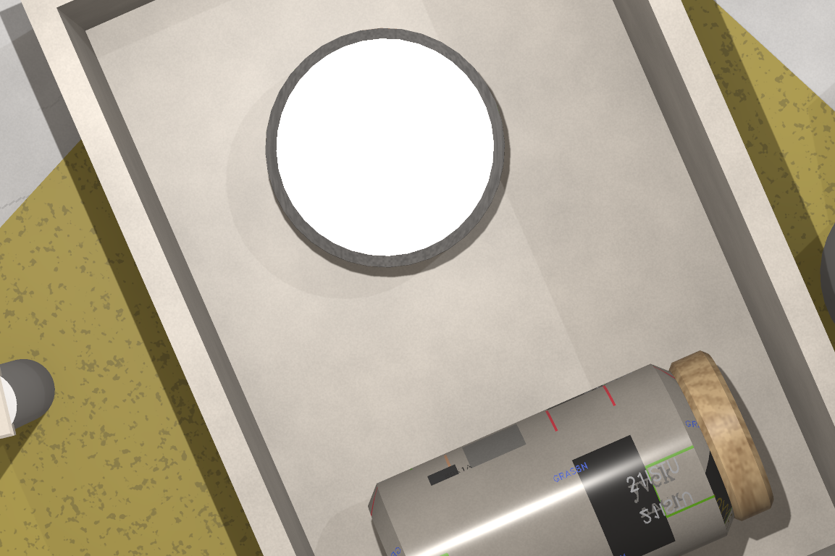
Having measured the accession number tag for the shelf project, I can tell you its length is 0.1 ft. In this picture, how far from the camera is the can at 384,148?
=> About 4.1 ft
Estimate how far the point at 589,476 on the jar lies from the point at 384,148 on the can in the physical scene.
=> About 0.5 ft
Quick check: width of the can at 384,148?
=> About 0.3 ft
